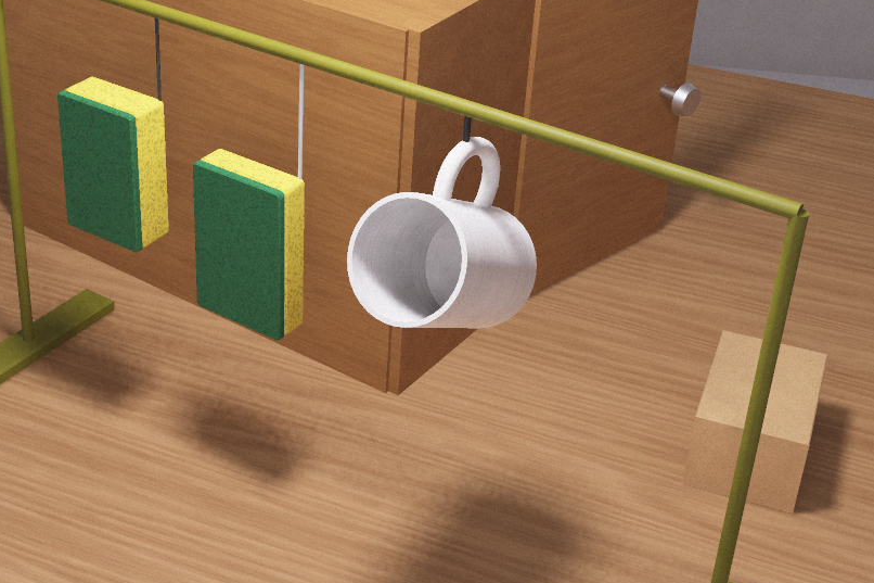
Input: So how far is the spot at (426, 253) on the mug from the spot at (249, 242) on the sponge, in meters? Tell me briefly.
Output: 0.108 m or so.
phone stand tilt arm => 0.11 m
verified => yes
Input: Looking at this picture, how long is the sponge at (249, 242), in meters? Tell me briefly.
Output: Around 0.109 m, longest side.
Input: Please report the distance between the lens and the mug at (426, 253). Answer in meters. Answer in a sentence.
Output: The depth is 0.873 m.
